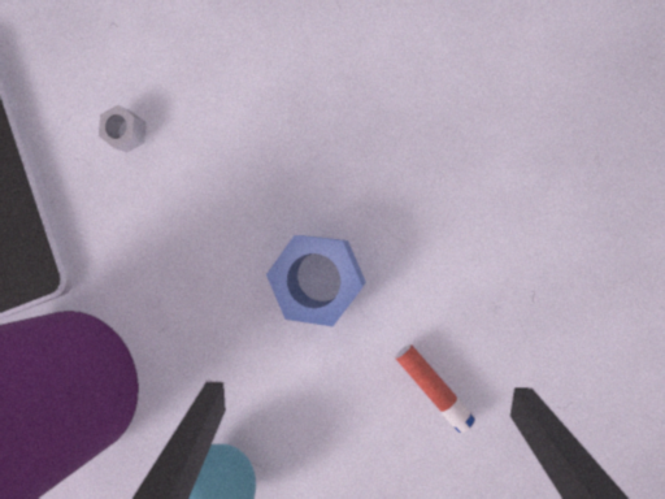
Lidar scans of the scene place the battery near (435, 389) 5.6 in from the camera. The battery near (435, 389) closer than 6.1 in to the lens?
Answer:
Yep.
